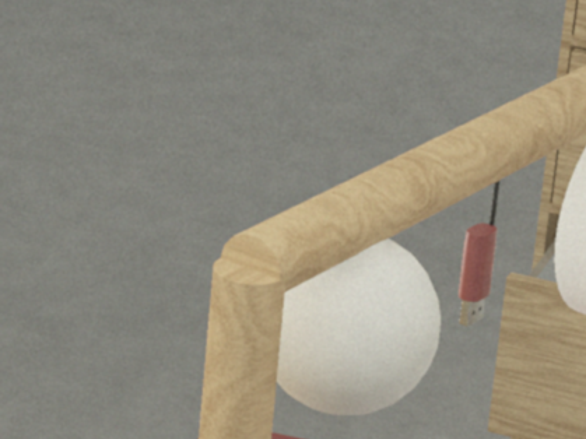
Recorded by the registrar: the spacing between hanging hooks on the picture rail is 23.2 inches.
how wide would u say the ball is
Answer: 2.7 inches
